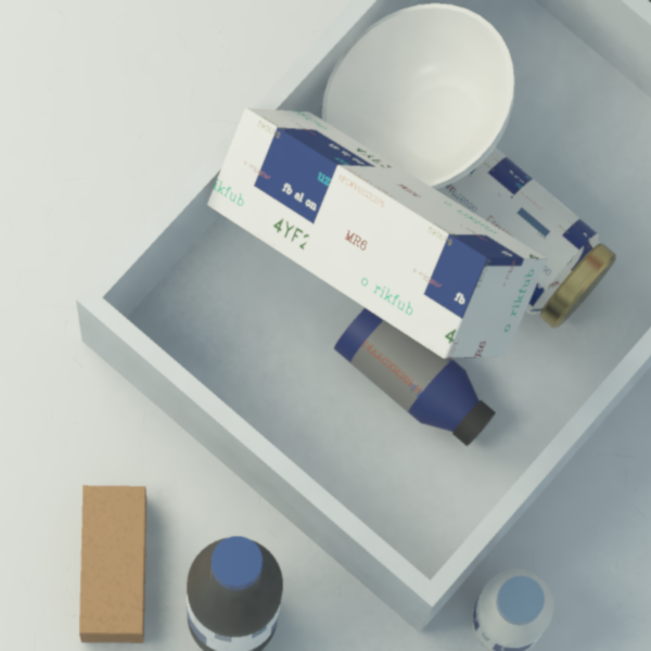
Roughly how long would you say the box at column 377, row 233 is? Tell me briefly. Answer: Maybe 0.22 meters.
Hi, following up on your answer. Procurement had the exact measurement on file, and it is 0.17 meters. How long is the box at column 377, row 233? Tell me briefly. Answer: 0.17 meters end to end.
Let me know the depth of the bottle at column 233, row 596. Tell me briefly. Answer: The depth is 1.5 meters.
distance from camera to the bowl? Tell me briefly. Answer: The camera is 1.66 meters from the bowl.
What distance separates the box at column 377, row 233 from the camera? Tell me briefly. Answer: 1.55 meters.
